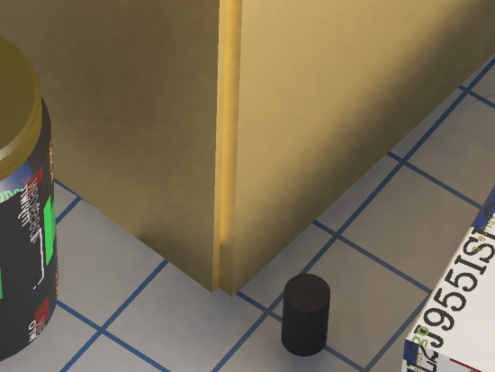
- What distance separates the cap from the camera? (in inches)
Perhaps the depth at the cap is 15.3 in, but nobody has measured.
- roughly 41.6 in
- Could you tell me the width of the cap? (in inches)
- roughly 0.6 in
